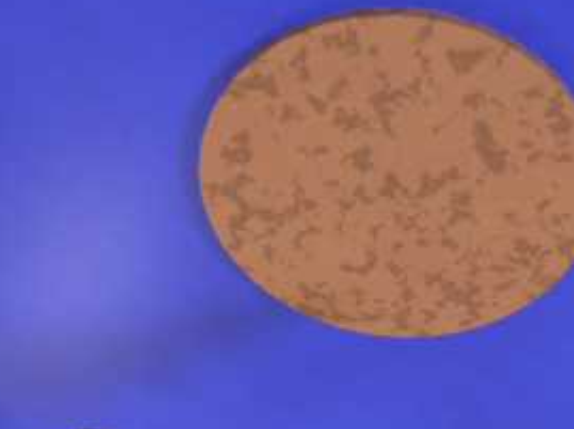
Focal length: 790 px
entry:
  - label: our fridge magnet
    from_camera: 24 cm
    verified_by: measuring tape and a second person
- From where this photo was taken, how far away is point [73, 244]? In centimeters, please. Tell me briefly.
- Estimated at 20.9 cm.
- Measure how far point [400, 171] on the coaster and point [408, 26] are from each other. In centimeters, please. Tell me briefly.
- 3.4 cm or so.
